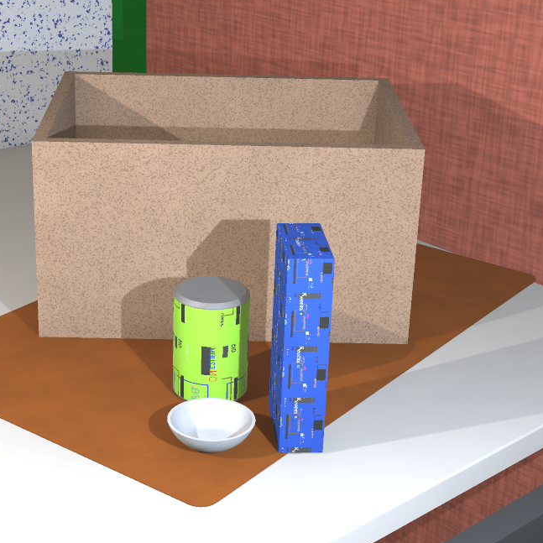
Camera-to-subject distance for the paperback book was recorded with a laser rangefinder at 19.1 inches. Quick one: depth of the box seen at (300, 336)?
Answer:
The depth is 43.1 inches.
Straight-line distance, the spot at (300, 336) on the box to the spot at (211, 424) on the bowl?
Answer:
~5.6 inches
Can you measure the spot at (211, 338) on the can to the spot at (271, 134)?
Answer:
~17.8 inches
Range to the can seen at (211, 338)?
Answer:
It's roughly 46.6 inches from the lens.
